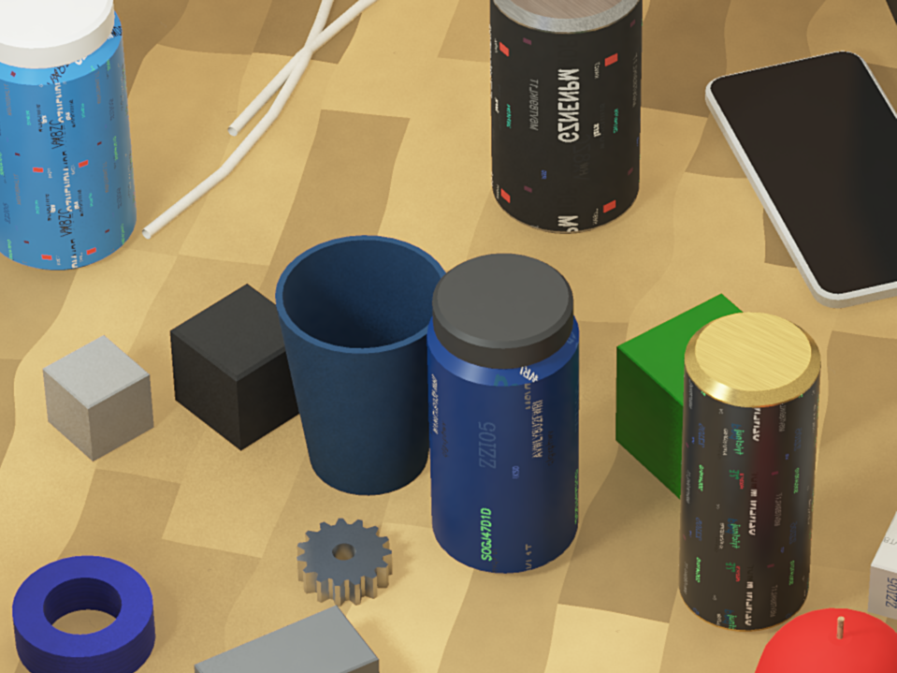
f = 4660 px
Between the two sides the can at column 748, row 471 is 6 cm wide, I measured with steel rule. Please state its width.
6 cm wide.
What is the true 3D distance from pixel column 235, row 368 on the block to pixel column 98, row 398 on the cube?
It comes to 7 cm.
